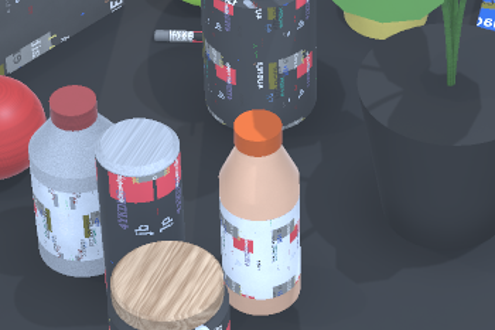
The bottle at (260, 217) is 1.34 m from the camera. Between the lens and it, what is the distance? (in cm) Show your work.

Distance ≈ 134.0 cm, as given
Answer: 134.0 cm
